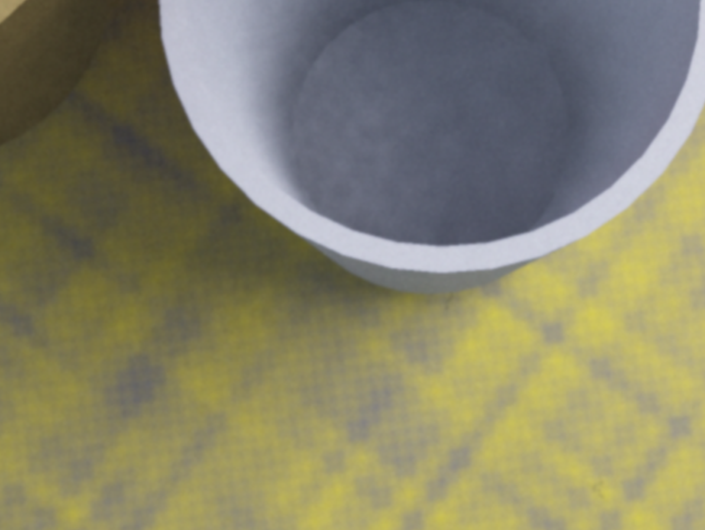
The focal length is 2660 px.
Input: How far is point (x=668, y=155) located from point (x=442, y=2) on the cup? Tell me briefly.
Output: Approximately 9.6 cm.
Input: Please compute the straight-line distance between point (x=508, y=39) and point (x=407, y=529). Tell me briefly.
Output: My estimate is 7.5 cm.
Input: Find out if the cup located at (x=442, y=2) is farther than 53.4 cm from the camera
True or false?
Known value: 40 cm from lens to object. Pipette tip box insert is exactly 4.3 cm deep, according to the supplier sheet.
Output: False.
